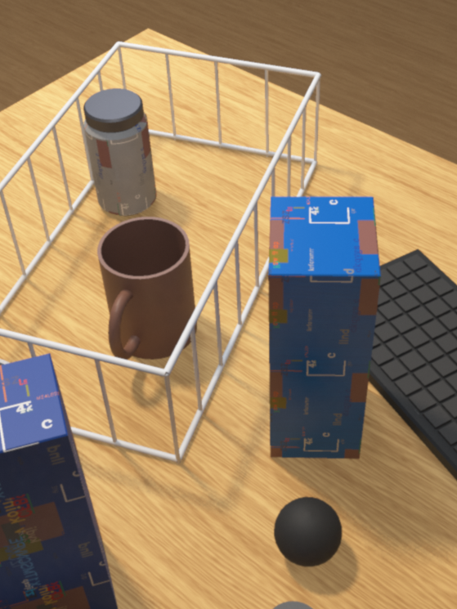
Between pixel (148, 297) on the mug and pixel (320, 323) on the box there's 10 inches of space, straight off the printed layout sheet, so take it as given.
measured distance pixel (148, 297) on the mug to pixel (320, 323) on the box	10 inches
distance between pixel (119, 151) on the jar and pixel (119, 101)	2.5 inches
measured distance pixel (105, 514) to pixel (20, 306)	13.1 inches
